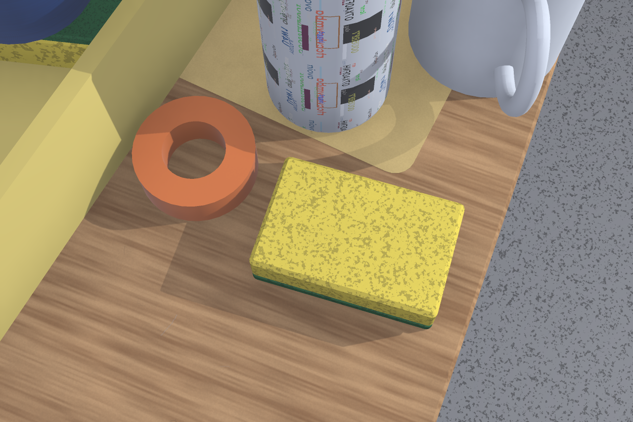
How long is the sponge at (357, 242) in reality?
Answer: About 8.9 cm
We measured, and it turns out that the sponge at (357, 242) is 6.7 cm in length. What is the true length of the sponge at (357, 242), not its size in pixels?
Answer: 6.7 cm
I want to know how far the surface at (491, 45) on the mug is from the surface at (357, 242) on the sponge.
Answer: About 8.6 cm
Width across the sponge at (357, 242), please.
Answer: About 4.6 cm
